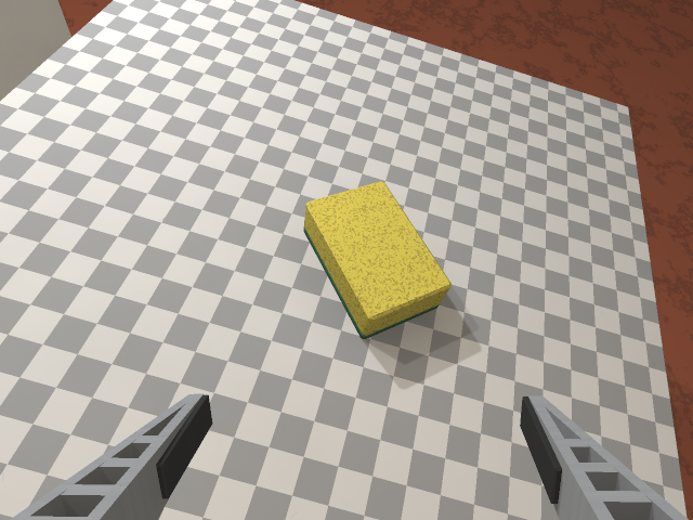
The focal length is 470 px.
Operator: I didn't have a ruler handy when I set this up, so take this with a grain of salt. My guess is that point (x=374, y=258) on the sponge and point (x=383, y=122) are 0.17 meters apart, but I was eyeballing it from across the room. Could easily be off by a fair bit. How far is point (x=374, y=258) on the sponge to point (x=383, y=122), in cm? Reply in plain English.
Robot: Approximately 19.3 centimetres.
